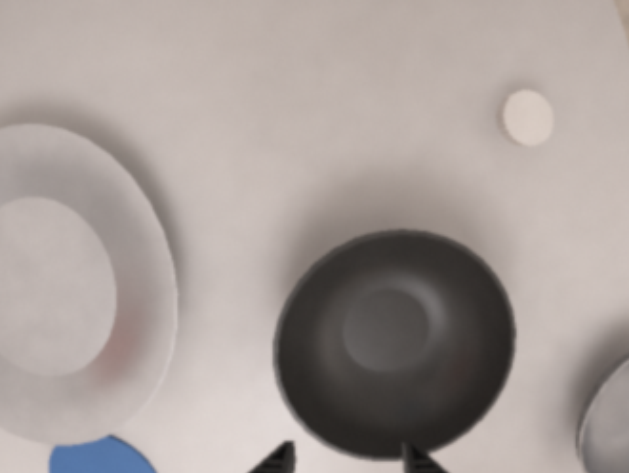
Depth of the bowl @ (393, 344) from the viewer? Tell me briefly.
Depth: 31.3 centimeters.
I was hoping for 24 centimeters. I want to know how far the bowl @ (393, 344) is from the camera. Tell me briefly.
Roughly 31.3 centimeters.
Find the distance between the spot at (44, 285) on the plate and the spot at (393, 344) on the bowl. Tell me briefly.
~24.8 centimeters
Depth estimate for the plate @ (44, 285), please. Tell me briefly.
Depth: 29.9 centimeters.
